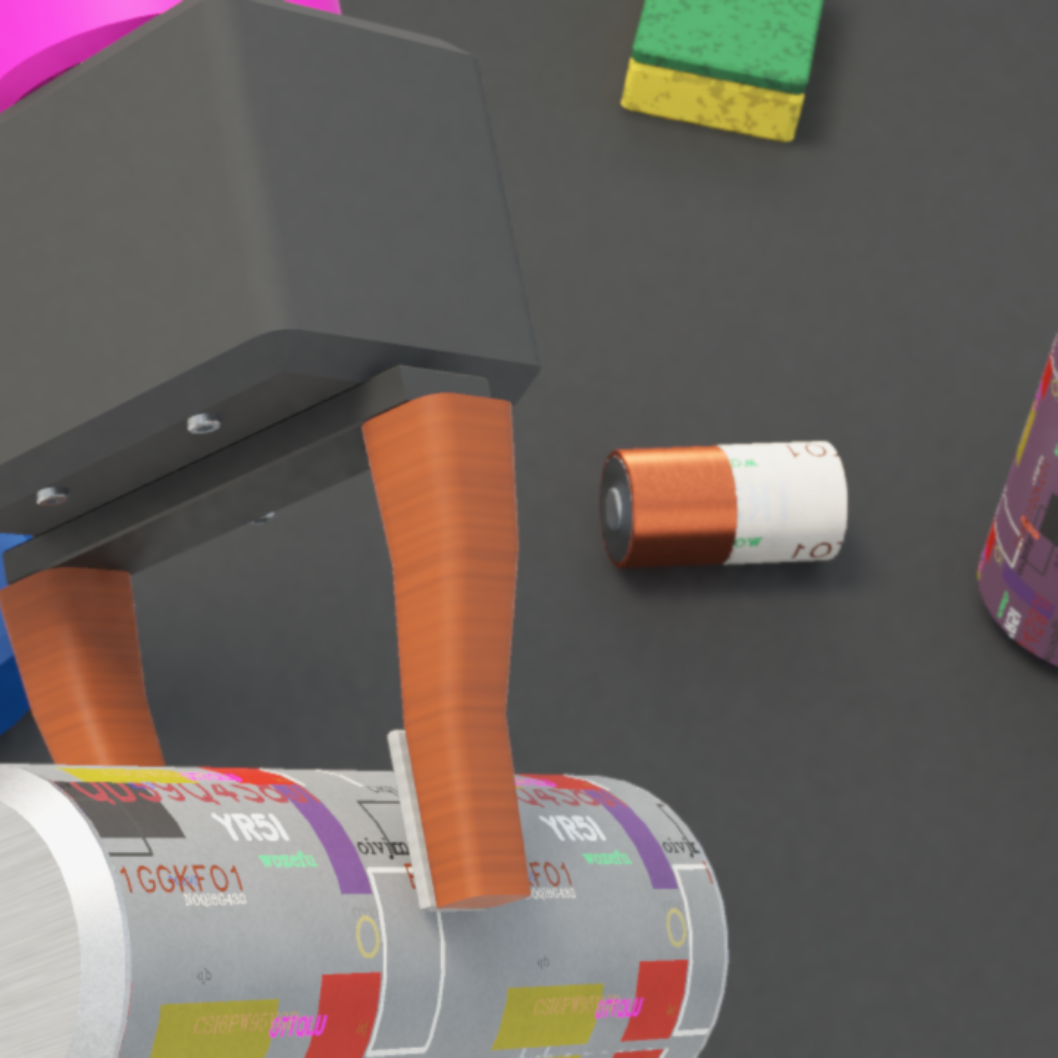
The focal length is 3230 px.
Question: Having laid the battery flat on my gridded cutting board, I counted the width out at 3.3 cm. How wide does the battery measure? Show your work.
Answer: True span = 3.3 cm (as stated)
There's nothing to calculate: the width is 3.3 cm.
